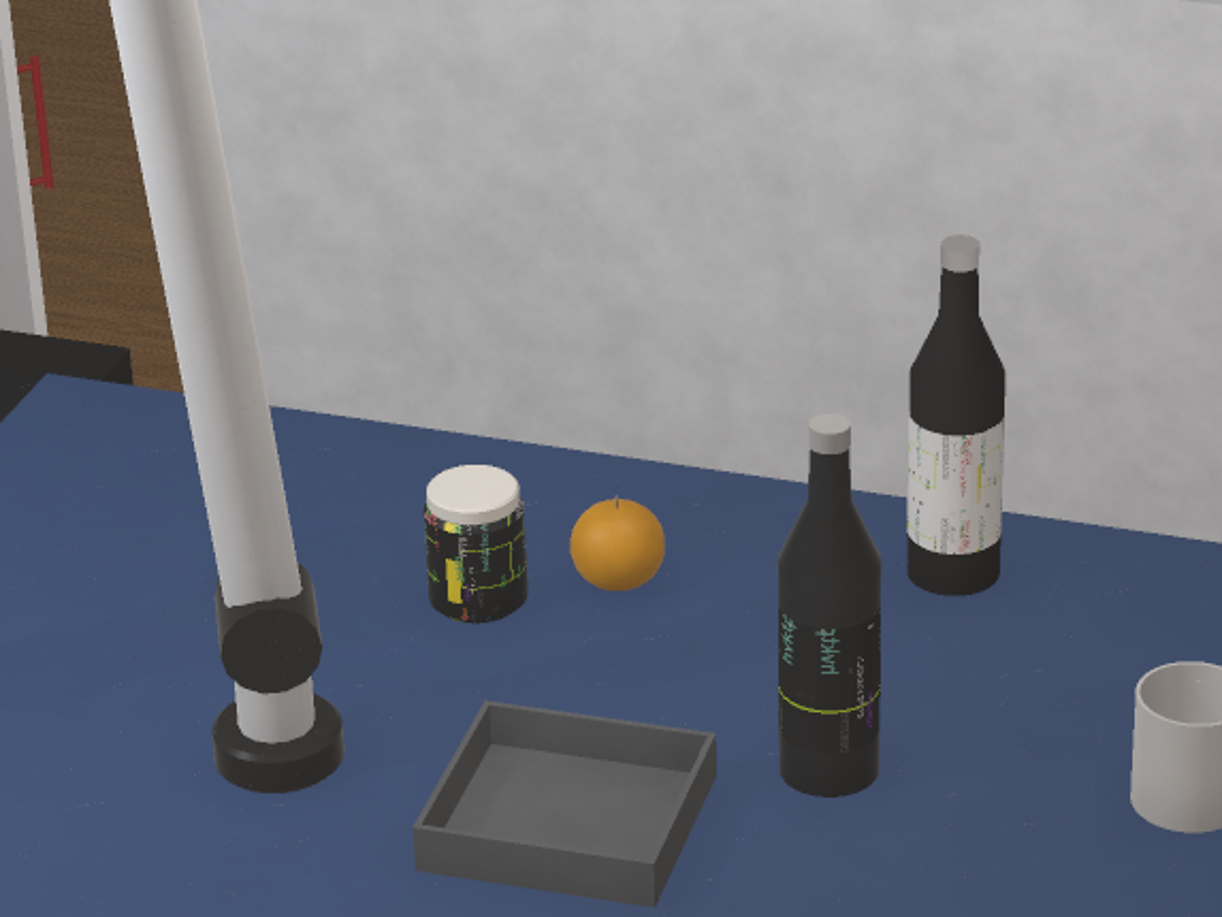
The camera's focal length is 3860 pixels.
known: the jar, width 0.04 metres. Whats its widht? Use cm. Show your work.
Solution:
Real span ~ 4.0 cm, as given
Answer: 4.0 cm
